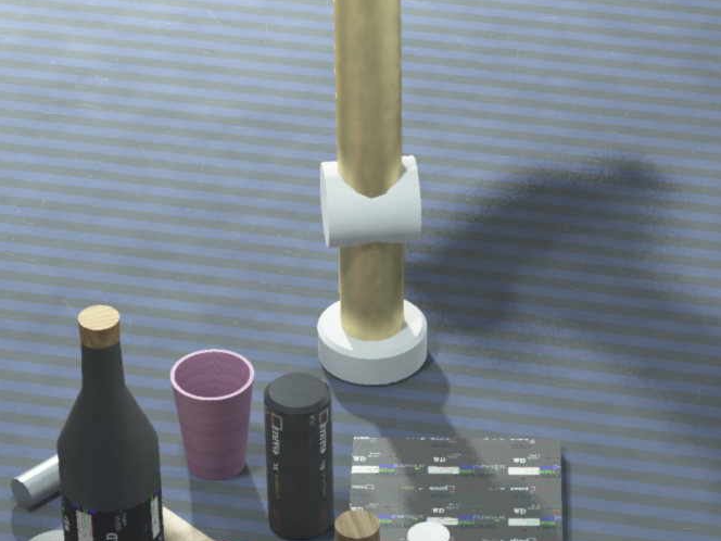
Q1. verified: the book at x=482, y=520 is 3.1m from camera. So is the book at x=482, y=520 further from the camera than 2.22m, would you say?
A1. yes

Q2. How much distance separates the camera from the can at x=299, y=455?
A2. approximately 3.04m

